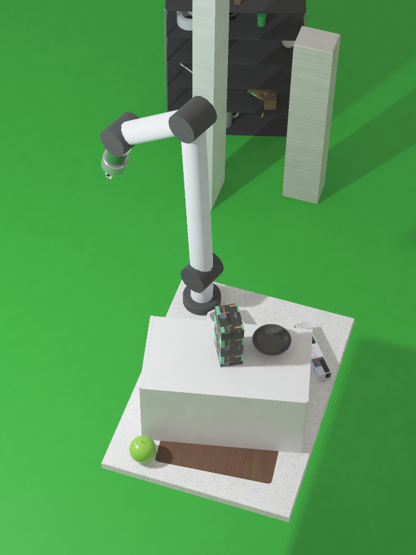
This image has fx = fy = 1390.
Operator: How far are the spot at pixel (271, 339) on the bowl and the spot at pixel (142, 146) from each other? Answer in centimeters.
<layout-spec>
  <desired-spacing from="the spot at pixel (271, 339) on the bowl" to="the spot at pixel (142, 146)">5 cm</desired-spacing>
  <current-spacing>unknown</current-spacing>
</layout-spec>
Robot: around 208 cm
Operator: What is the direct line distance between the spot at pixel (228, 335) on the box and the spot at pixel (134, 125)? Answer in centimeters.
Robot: around 68 cm
